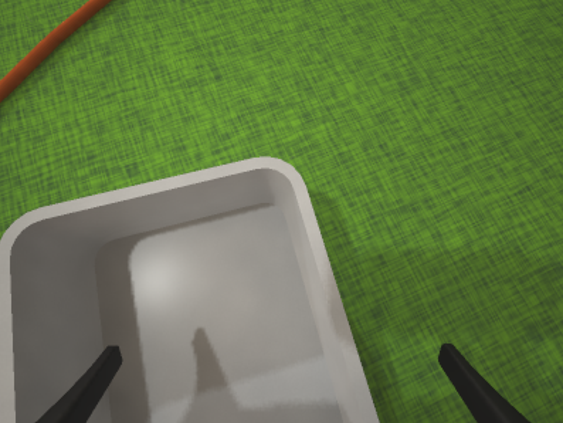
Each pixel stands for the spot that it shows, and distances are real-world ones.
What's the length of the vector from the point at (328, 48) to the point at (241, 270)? ~14.1 centimeters
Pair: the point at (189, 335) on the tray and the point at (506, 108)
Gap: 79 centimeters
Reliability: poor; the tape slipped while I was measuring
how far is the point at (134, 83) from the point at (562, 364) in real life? ~26 centimeters
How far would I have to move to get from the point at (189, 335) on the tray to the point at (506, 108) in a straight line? ~21.2 centimeters
